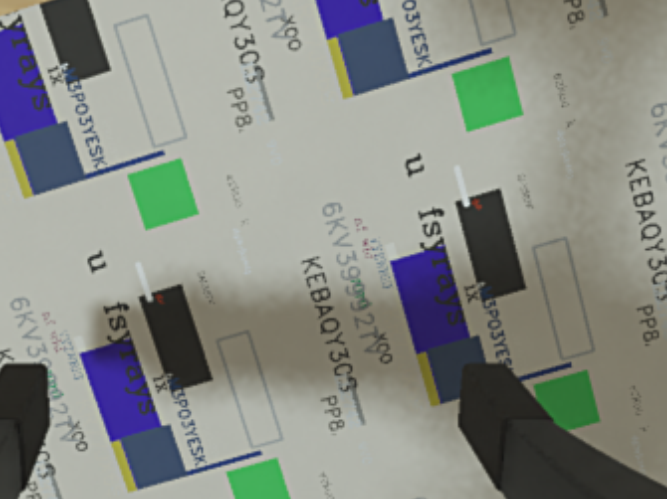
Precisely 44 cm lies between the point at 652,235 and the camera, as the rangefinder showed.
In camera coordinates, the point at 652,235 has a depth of 44 cm.
